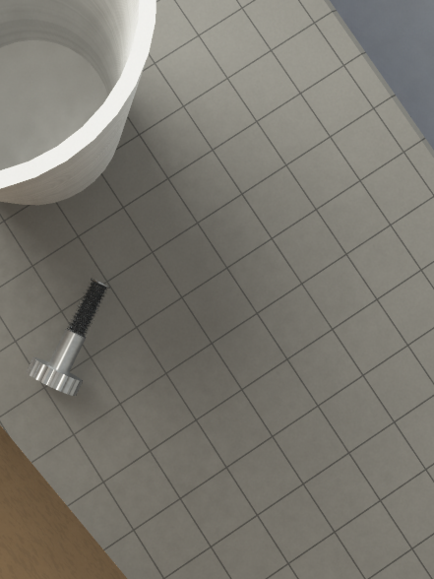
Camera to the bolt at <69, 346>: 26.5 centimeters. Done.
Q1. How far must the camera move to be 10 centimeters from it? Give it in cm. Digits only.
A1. 16.5

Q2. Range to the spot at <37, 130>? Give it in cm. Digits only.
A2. 27.3

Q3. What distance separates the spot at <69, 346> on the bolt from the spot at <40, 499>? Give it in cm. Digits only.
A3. 4.2

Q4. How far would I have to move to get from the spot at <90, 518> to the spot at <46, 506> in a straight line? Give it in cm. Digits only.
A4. 2.5

